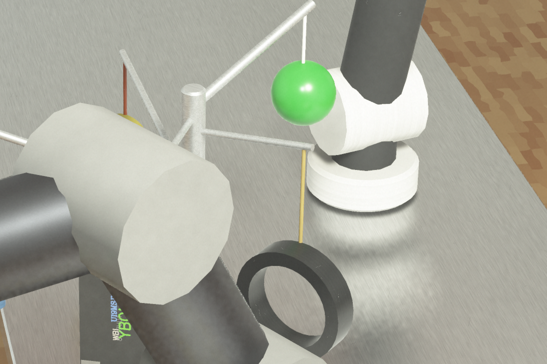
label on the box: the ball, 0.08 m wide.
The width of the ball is 0.08 m.
